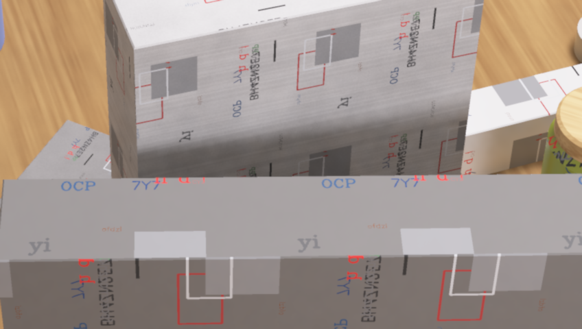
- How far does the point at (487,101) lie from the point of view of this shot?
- 1.27 m
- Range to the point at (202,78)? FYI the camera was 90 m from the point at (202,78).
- I think there's been a mix-up: it looks like 0.99 m, not 90 m.
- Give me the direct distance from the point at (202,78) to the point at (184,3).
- 0.04 m
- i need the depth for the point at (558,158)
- 1.12 m
